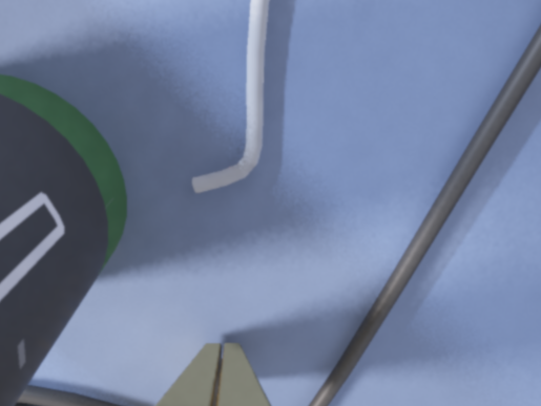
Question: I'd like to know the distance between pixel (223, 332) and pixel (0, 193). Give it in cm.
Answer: ~7.7 centimetres

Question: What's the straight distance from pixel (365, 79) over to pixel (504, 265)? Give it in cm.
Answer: ~6.5 centimetres

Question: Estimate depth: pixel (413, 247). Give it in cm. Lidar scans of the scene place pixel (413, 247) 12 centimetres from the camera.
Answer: 12 centimetres

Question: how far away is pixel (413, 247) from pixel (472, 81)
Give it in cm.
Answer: ~4.5 centimetres

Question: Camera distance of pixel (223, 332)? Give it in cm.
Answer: ~13.5 centimetres

